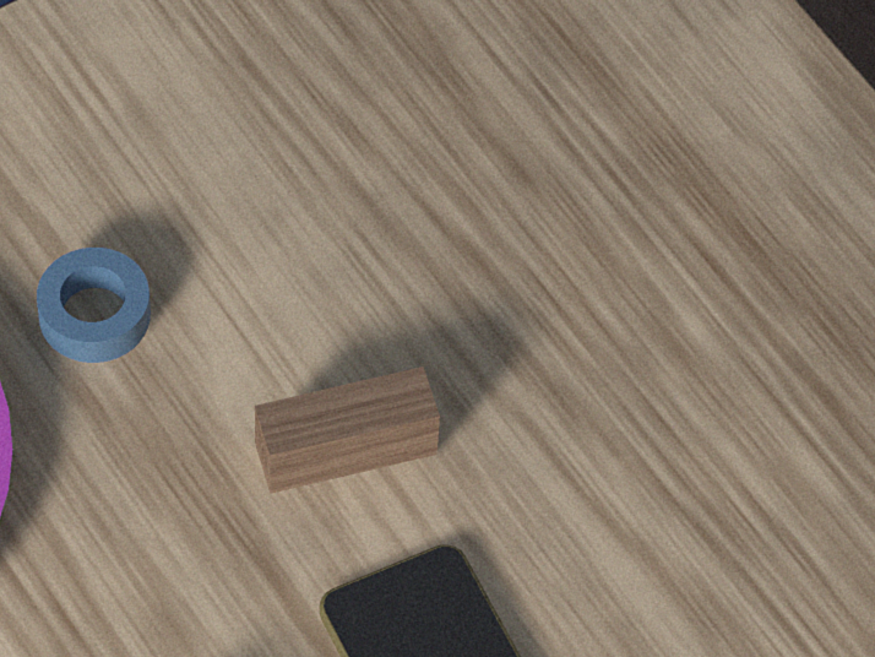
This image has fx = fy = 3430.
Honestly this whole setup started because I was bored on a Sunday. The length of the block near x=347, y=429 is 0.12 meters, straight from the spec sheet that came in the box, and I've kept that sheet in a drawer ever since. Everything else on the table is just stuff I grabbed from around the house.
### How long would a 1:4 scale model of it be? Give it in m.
0.03 meters

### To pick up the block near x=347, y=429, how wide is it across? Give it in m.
Roughly 0.06 meters

